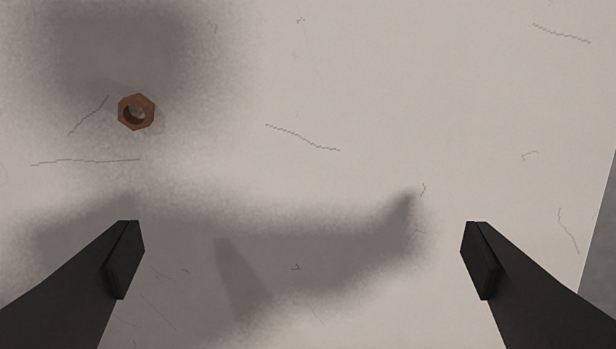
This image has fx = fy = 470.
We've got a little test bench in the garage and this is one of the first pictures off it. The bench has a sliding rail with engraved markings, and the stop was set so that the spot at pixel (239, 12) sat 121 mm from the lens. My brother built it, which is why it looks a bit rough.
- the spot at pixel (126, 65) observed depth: 127 mm
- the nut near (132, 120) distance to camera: 132 mm
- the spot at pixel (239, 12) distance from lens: 121 mm
